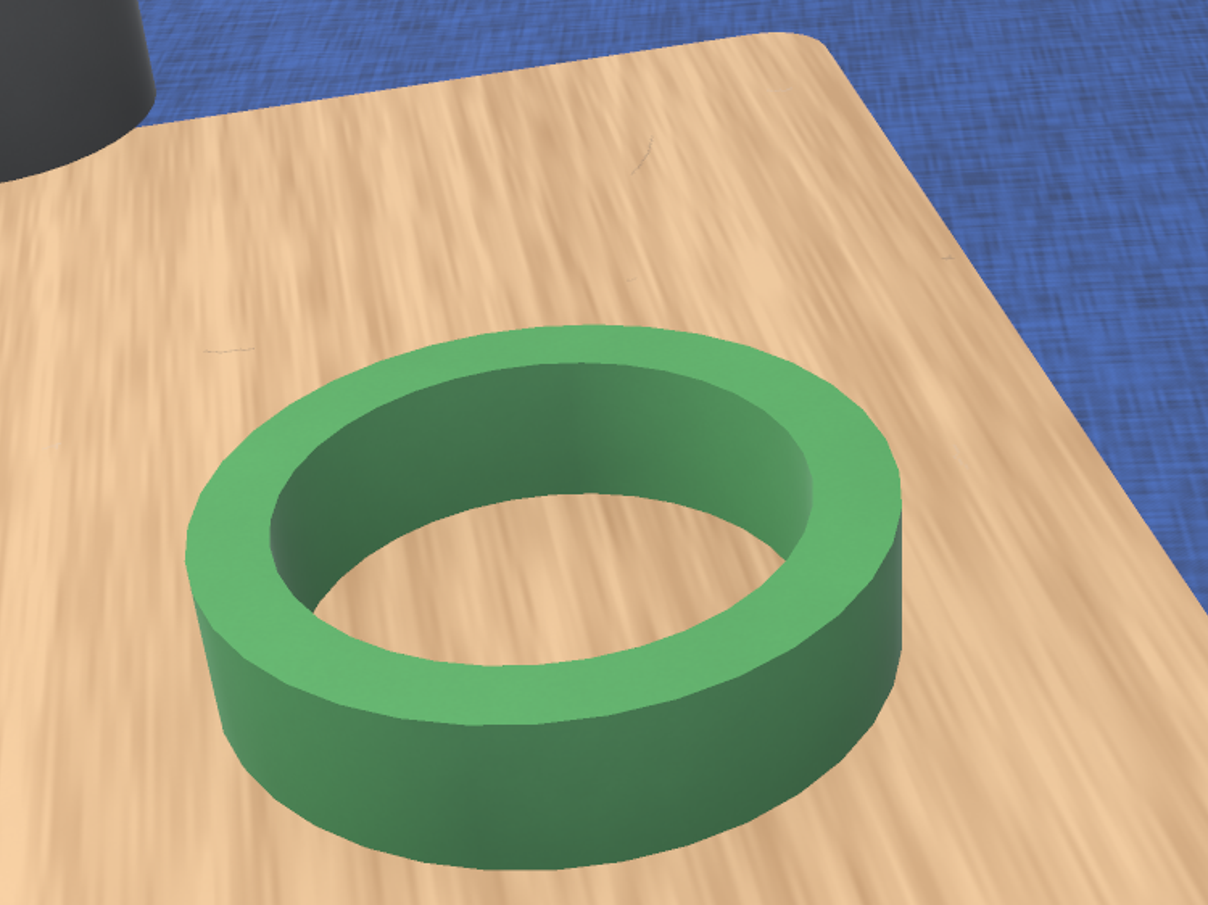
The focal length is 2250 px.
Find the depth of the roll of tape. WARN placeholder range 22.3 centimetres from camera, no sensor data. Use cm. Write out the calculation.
True size: about 9.4 cm
Edge pixels: (197, 613), (901, 581)
Size in pixels = sqrt((901 - 197)^2 + (613 - 581)^2) = 705 px
Depth = focal length * true size / size in pixels = 2250 * 9.4 / 705 = 30.0 cm
